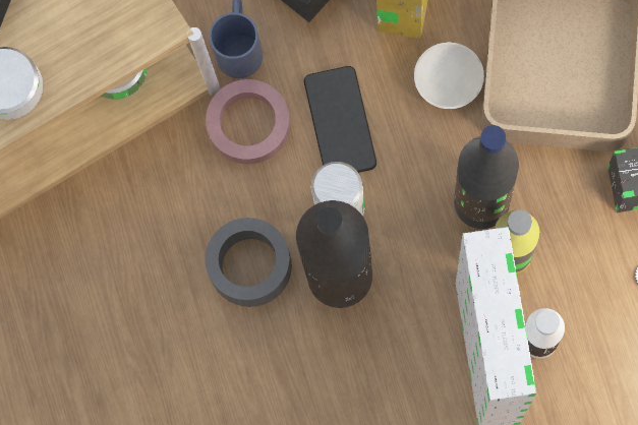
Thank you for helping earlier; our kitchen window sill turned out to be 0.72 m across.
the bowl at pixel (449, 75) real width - 0.09 m
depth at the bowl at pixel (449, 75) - 2.26 m
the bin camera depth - 2.27 m
